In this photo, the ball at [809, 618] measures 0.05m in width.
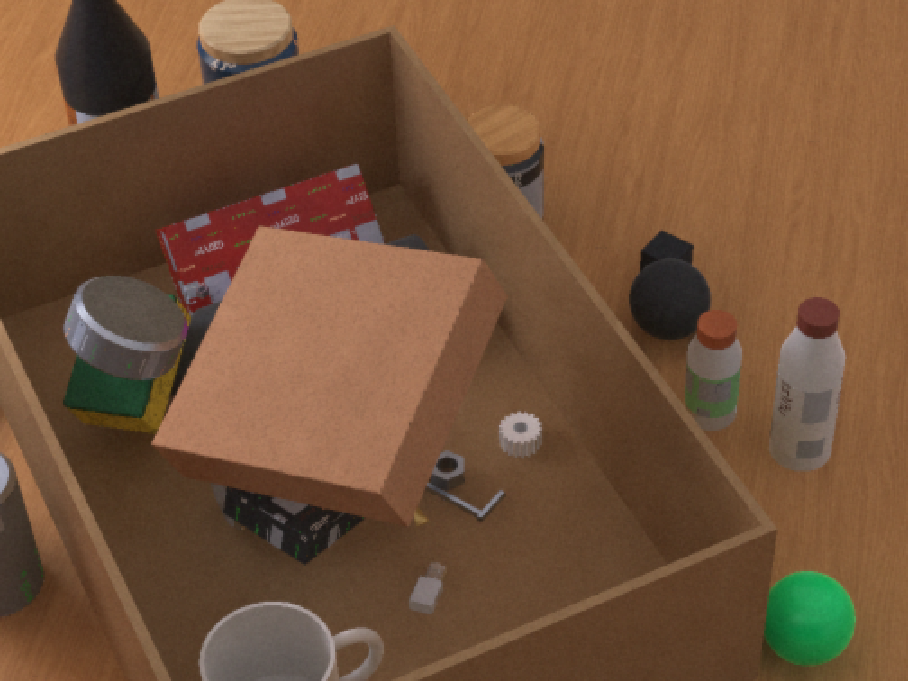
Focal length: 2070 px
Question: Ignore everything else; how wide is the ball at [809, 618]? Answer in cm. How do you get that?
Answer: True size = 5.0 cm (as stated)
There's nothing to calculate: the width is 5.0 cm.
